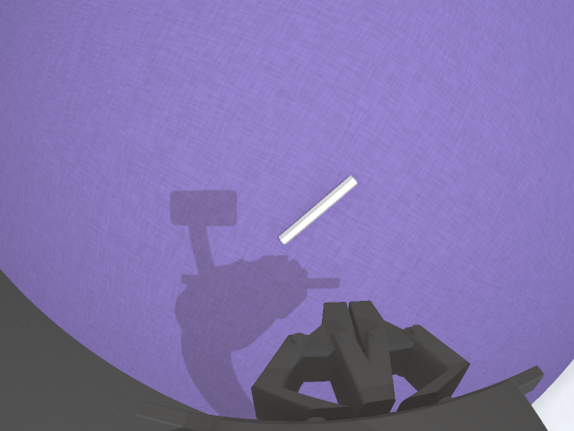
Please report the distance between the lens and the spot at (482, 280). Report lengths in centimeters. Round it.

~23 centimetres

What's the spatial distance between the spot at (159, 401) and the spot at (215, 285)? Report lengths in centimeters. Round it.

~40 centimetres

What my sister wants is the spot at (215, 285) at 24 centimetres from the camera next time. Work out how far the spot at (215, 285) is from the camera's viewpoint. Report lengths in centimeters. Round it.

~25 centimetres

